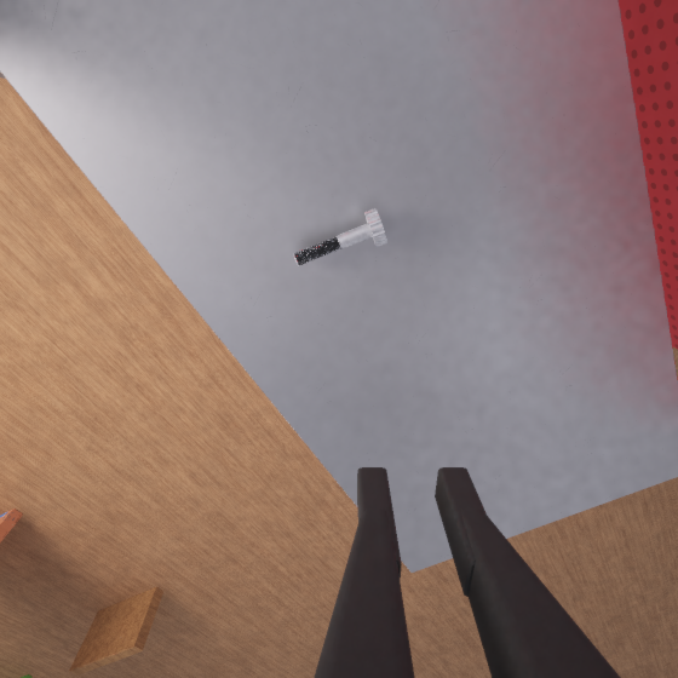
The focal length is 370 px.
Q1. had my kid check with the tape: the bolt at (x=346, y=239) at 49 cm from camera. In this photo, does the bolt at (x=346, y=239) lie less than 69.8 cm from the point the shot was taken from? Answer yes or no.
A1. yes

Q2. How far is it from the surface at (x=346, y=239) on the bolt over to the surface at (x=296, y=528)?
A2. about 192.4 cm

